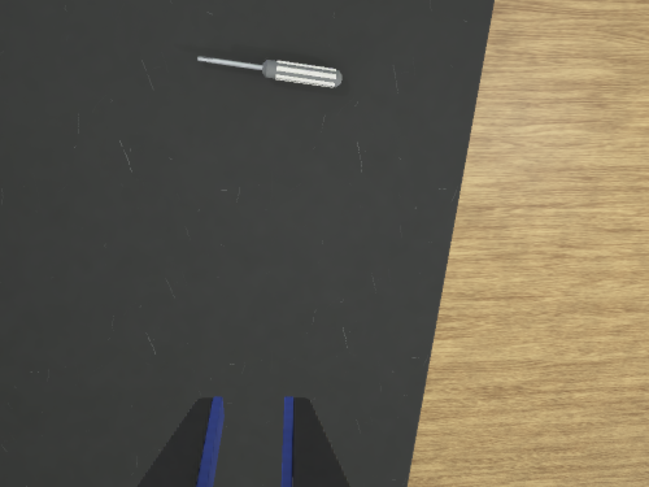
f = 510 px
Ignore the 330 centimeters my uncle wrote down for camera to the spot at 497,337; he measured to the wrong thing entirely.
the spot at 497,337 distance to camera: 155 centimeters
